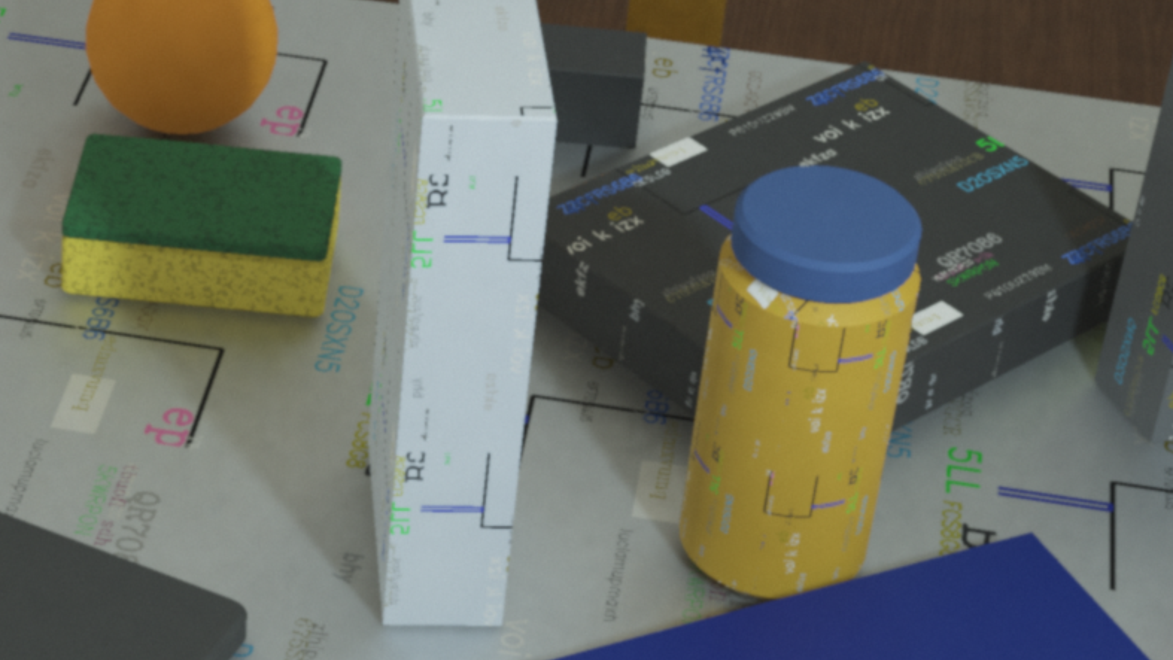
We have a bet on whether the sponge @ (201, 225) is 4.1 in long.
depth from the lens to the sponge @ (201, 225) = 45.4 in.
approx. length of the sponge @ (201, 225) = 3.8 in.
